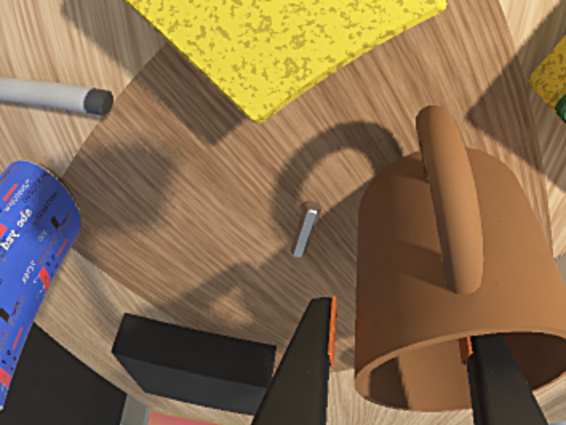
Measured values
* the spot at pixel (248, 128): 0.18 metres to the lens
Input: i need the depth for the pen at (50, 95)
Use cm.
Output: 16.2 centimeters
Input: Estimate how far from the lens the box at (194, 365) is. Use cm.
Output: 32.6 centimeters
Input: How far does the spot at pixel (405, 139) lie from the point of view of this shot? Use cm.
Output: 16.7 centimeters
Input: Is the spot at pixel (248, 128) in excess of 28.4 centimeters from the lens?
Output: nope
